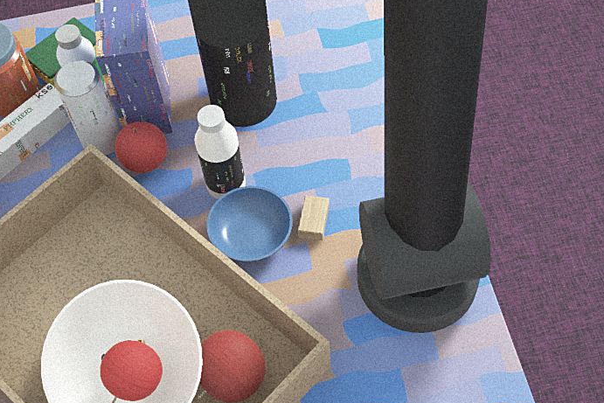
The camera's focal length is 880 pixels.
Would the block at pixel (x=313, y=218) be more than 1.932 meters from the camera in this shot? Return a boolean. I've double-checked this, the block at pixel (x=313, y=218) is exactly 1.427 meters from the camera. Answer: false
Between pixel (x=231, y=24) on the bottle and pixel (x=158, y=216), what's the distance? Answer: 0.322 meters
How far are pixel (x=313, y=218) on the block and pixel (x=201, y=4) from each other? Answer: 0.379 meters
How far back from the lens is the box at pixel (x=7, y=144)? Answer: 1.494 meters
